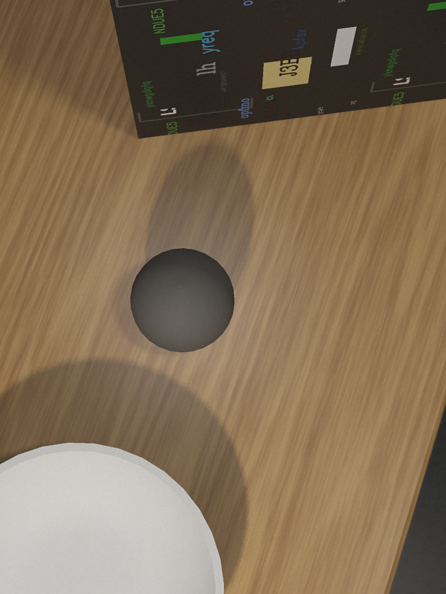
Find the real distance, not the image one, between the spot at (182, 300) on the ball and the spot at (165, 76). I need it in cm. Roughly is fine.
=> 8 centimeters
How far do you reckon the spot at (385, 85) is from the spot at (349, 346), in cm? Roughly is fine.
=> 11 centimeters
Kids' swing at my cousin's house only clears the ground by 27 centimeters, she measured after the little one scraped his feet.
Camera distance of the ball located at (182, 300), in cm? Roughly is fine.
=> 42 centimeters
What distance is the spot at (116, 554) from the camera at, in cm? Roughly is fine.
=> 43 centimeters
